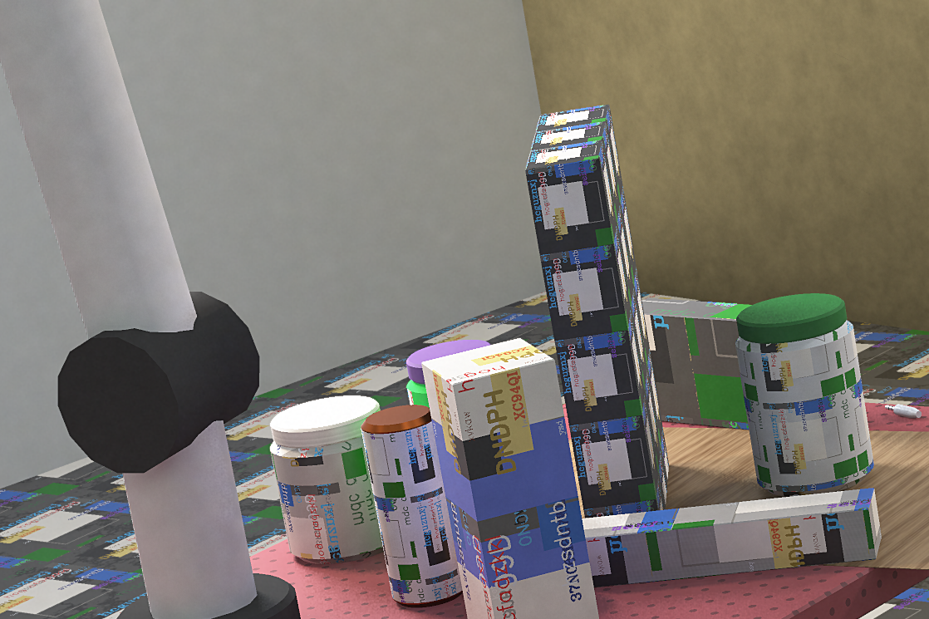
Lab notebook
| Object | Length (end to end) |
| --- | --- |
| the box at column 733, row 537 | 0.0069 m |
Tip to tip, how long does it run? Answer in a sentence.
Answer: It looks closer to 0.2 m, so I'd double-check that 0.0069 m.
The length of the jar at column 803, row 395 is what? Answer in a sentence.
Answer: It's about 0.14 m long.
